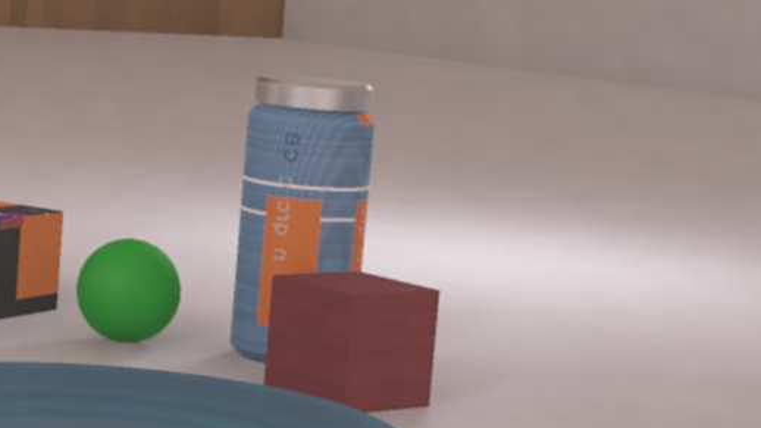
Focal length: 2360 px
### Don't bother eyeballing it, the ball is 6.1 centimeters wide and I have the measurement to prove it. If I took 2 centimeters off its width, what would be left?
4.1 centimeters

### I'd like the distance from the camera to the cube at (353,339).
126.8 centimeters

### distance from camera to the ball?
139.8 centimeters

